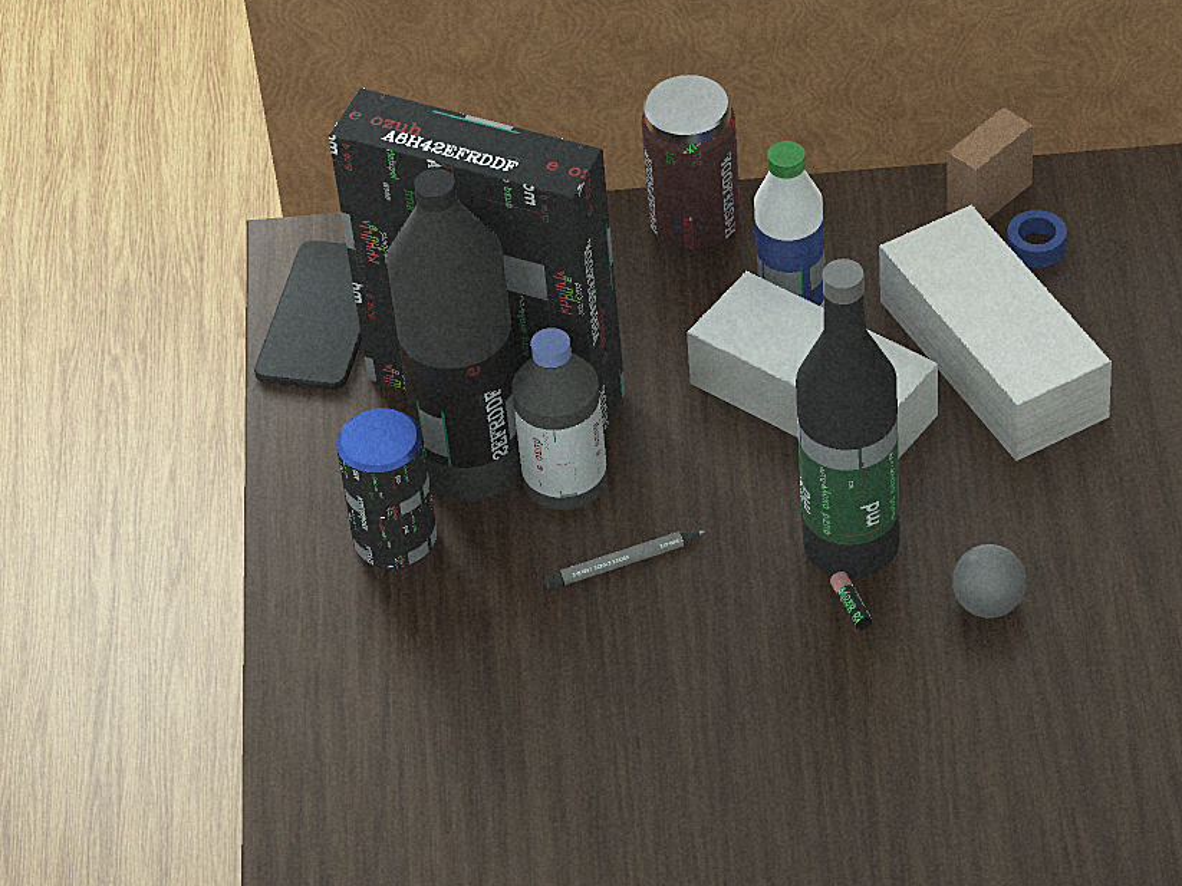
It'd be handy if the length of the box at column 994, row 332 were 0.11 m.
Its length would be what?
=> around 0.22 m
